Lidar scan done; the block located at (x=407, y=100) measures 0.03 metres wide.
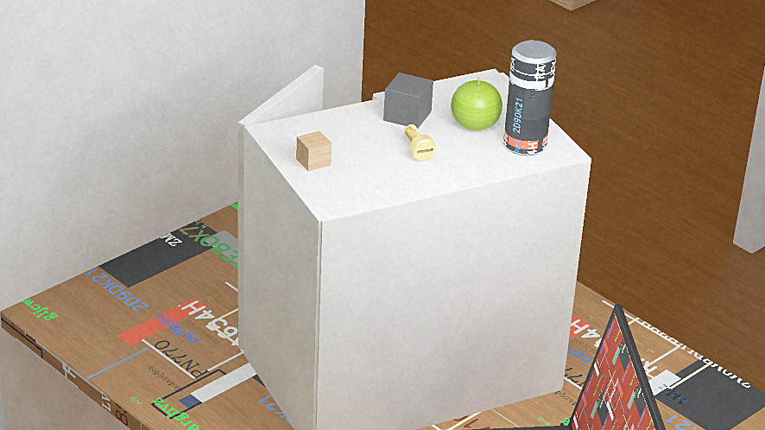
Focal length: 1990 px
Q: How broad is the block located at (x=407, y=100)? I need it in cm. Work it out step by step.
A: Actual size = 3.0 cm, as given
There's nothing to calculate: the width is 3.0 cm.
